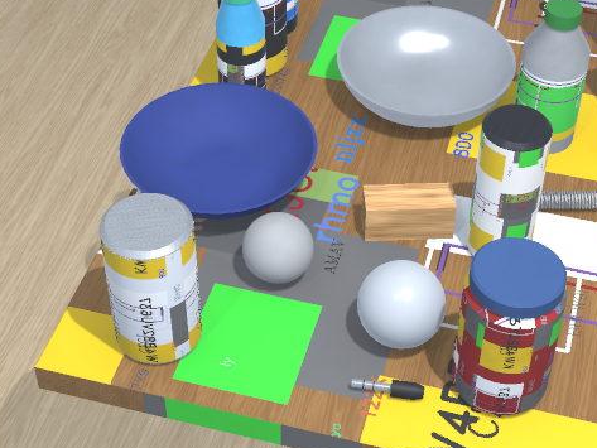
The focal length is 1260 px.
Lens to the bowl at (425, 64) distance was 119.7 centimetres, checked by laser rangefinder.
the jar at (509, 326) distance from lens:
83.9 centimetres
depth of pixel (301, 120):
108.9 centimetres
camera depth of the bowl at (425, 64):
119.7 centimetres
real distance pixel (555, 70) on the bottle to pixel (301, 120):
22.1 centimetres
